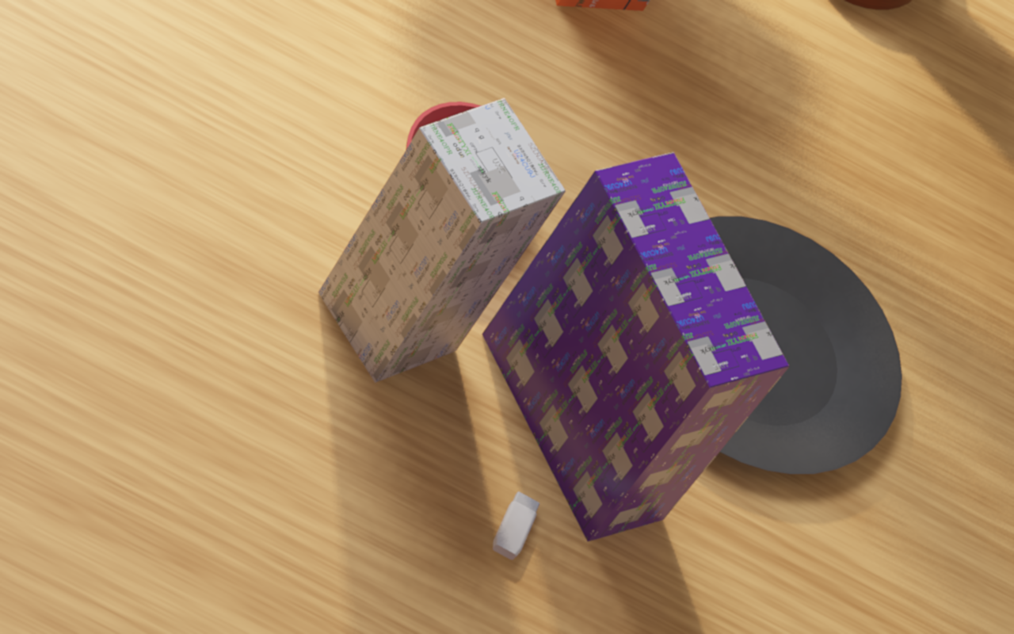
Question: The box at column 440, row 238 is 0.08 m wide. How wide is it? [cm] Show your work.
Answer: Physical size ≈ 8.0 cm (your figure)
So the width is 8.0 cm.
